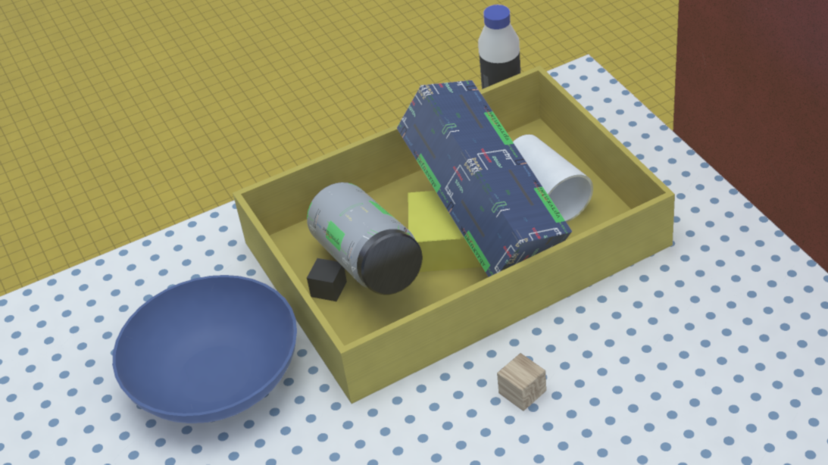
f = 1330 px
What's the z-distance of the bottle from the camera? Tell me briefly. 1.52 metres, roughly.
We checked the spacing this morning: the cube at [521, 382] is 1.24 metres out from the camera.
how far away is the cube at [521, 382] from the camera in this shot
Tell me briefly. No need to estimate: it's 1.24 metres.
